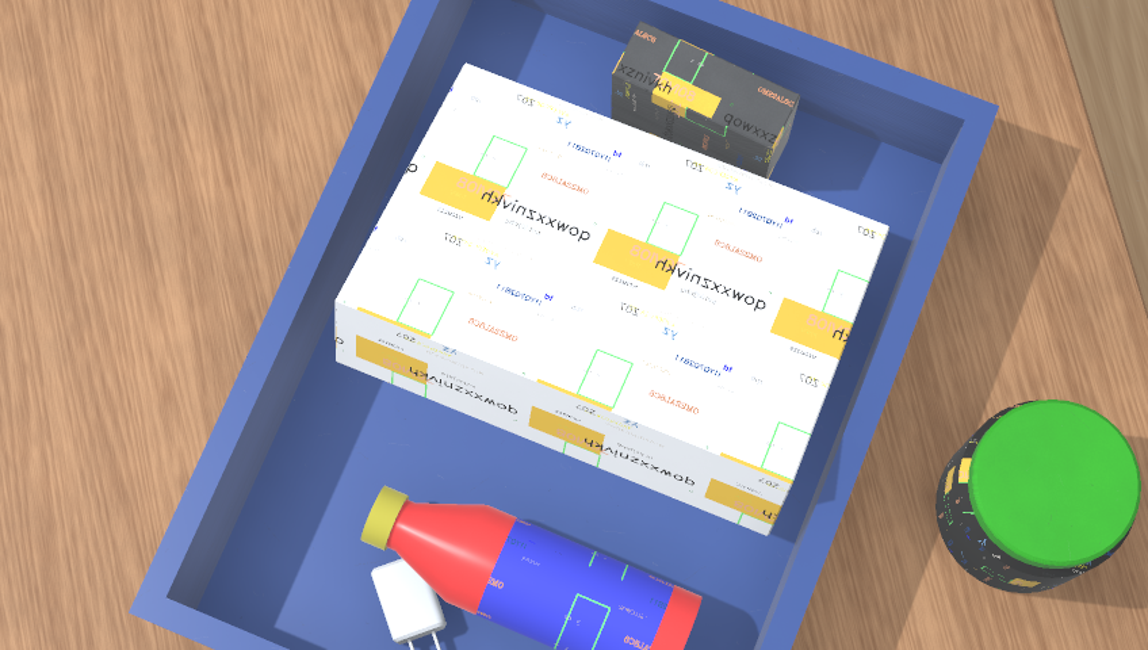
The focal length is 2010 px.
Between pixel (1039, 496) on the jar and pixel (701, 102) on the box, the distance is 25.9 centimetres.
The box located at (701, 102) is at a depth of 102.3 centimetres.
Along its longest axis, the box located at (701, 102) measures 9.5 centimetres.
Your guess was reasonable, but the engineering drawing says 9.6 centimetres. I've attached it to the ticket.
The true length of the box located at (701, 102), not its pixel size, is 9.6 centimetres.
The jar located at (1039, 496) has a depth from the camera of 95.9 centimetres.
